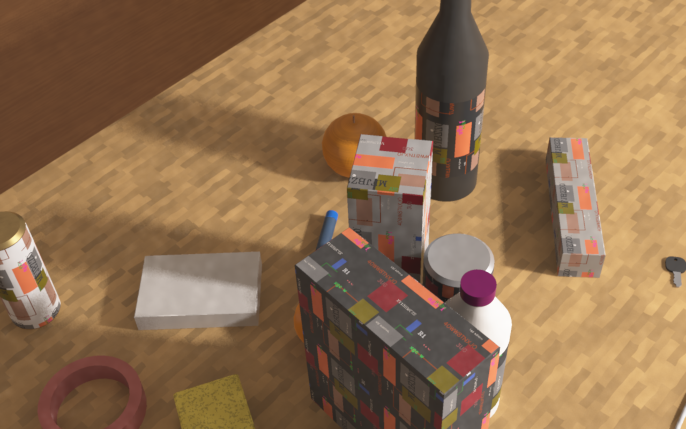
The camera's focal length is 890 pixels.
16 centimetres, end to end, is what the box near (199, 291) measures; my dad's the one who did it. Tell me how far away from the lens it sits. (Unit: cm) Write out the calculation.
Real size ≈ 16.0 cm (from the question)
Opposite edges: (138, 293), (260, 288)
Size in the image = √((260 - 138)² + (293 - 288)²) = 122 px
Distance from the camera = focal length · real size / size in the image = 890 · 16.0 / 122 = 116.7 cm
